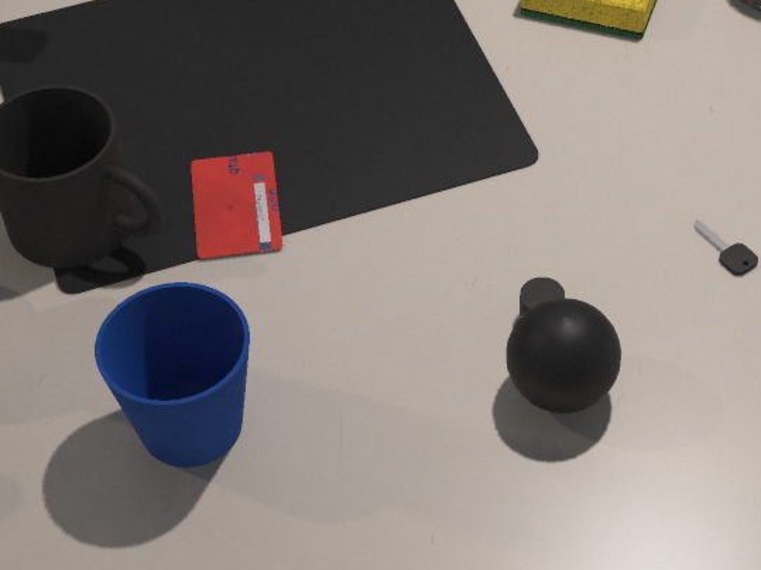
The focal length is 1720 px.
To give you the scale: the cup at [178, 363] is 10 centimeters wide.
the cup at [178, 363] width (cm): 10
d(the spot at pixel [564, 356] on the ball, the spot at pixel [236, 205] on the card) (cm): 34
